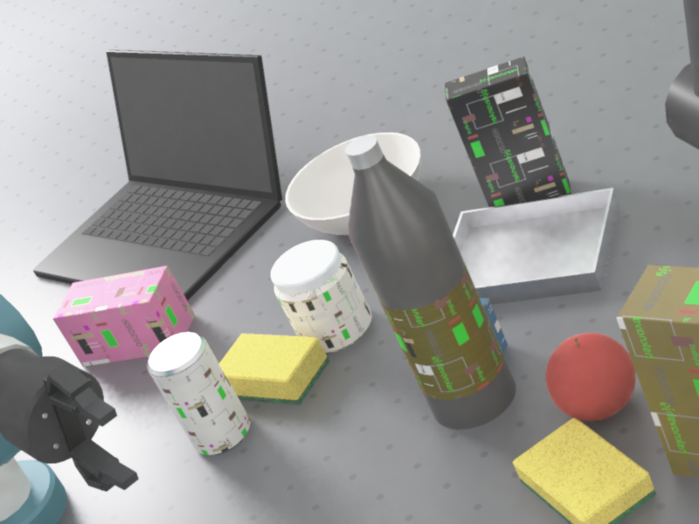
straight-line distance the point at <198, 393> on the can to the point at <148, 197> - 0.61m
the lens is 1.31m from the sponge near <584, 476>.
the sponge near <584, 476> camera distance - 1.31m
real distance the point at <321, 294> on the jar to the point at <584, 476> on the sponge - 0.4m
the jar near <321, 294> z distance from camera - 1.6m
